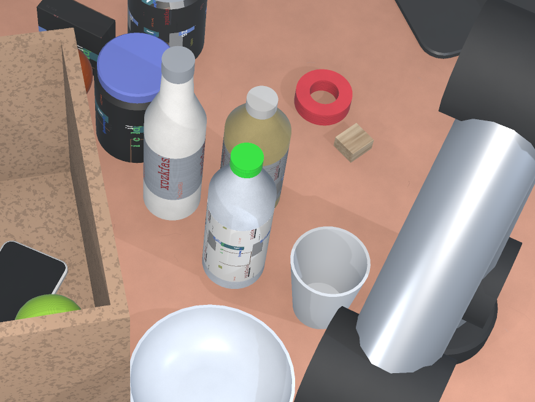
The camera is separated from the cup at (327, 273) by 1.35 metres.
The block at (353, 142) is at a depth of 1.44 metres.
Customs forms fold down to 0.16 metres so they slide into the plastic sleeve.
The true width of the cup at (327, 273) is 0.07 metres.
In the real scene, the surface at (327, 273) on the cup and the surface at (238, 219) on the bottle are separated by 0.15 metres, point to point.
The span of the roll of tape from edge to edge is 0.06 metres.
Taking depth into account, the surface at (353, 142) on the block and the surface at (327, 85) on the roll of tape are 0.08 metres apart.
